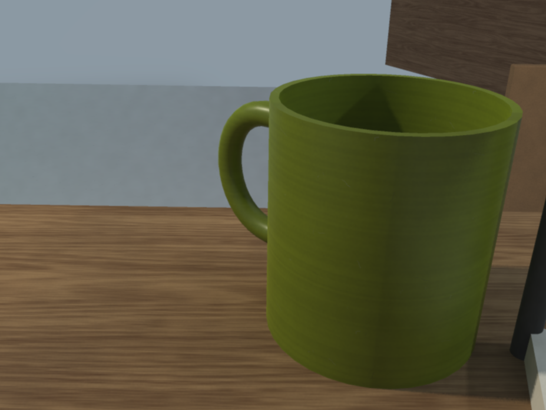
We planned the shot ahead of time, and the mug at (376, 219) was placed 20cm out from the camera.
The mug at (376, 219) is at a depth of 20cm.
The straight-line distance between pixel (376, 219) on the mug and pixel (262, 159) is 374cm.
